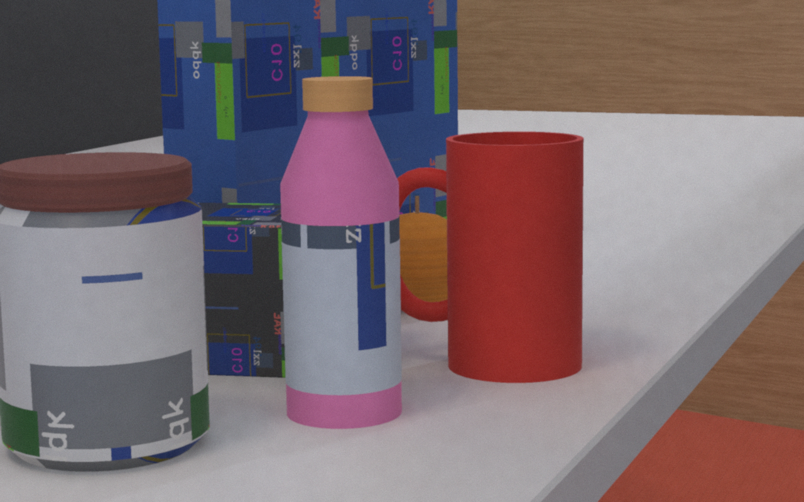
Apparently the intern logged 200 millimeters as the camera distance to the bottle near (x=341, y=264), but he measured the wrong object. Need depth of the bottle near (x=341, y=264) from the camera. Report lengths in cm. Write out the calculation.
Real span ~ 5.0 cm
Edges: (282, 253), (399, 251)
Apparent span = sqrt((399 - 282)**2 + (253 - 251)**2) = 117 px
Focal length ~ 1530 px
Distance = focal length * real span / apparent span = 1530 * 5.0 / 117 = 65.4 cm
